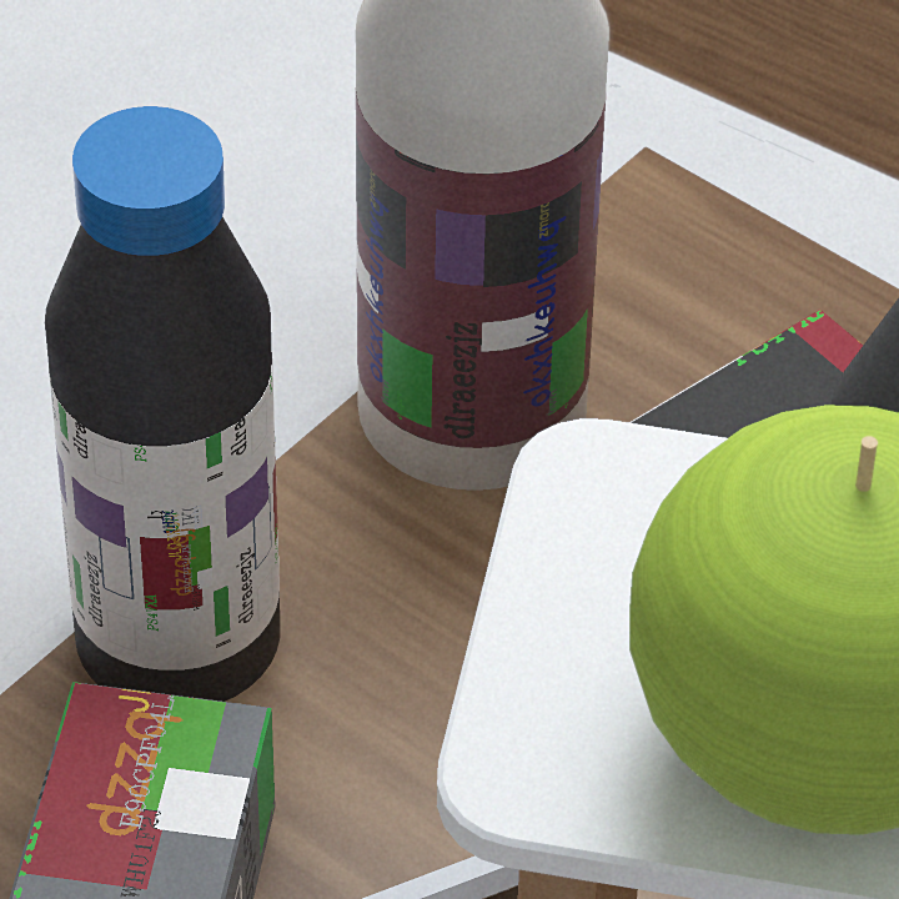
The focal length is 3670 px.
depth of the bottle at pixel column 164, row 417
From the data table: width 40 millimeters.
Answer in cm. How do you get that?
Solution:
Actual span ≈ 4.0 cm (your figure)
Endpoints: (52, 409), (273, 400)
Span in the image = √((273 − 52)² + (409 − 400)²) = 221 px
Distance from the camera = focal length × actual span / span in the image = 3670 × 4.0 / 221 = 66.4 cm
